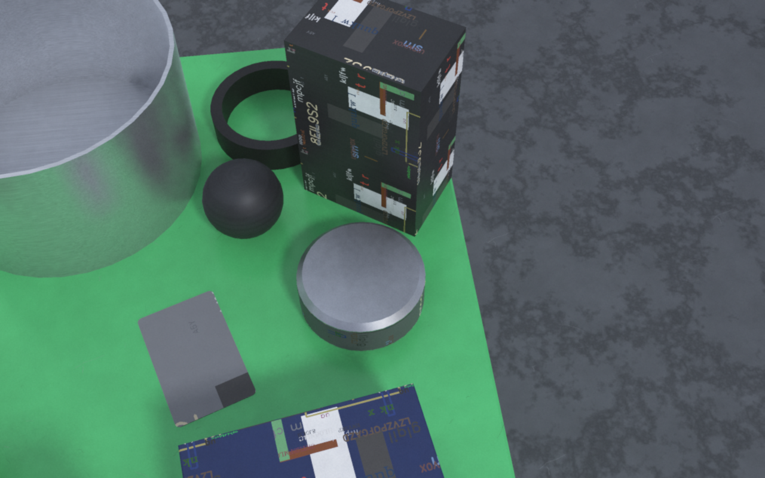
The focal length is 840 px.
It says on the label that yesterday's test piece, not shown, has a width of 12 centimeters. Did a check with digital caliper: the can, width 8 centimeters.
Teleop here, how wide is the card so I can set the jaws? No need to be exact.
approximately 5 centimeters

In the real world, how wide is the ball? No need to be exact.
approximately 5 centimeters

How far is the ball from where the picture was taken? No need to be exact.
approximately 55 centimeters

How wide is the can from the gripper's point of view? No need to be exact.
8 centimeters

